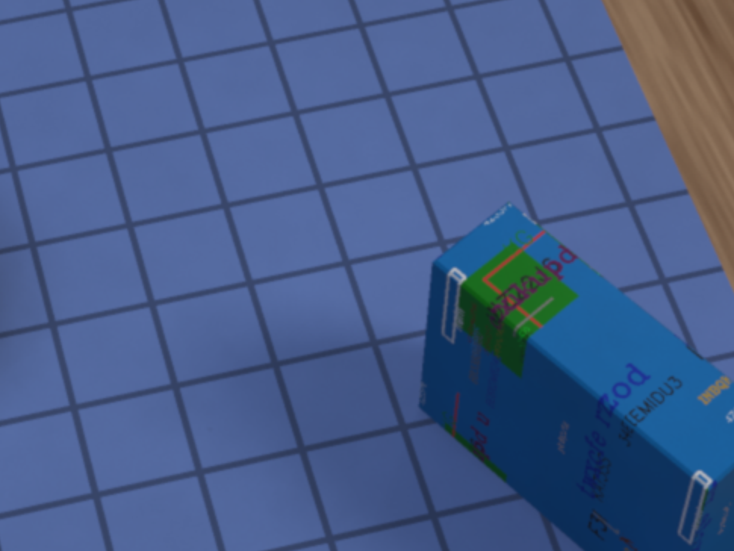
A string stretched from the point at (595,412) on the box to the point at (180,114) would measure 0.183 m.
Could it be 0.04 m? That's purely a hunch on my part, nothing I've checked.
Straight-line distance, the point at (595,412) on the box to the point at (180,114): 0.183 m.
